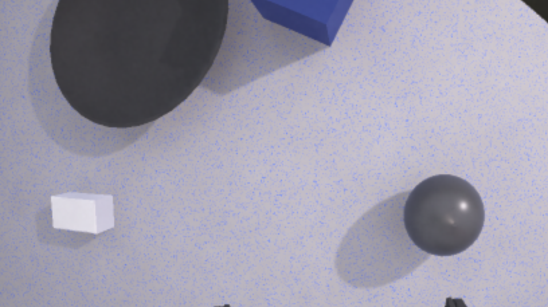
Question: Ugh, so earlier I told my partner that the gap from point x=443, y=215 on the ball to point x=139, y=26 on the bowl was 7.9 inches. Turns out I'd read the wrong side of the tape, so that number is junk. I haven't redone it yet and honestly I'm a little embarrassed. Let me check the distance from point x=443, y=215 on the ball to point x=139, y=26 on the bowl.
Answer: Around 10.8 inches

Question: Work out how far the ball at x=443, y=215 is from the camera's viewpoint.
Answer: Around 8.8 inches

